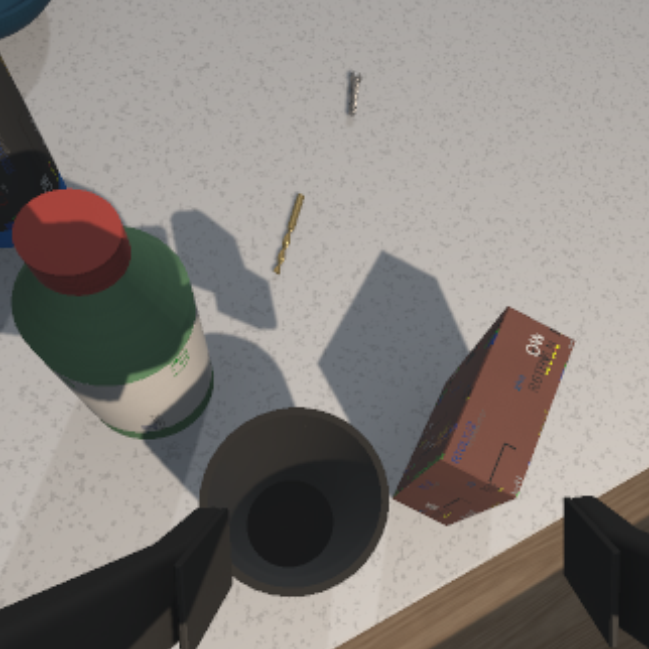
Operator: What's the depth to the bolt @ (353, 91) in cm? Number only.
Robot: 40.6
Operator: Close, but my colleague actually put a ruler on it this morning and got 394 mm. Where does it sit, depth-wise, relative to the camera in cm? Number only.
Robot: 39.4
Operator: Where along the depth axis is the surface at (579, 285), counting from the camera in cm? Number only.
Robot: 35.7
